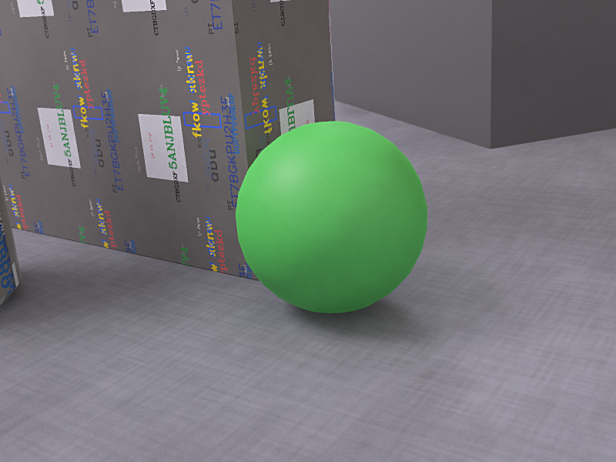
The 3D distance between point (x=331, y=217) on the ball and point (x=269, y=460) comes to 0.075 metres.
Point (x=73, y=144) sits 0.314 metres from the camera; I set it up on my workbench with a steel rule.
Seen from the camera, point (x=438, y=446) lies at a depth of 0.173 metres.
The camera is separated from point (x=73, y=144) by 0.314 metres.
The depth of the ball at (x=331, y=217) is 0.211 metres.
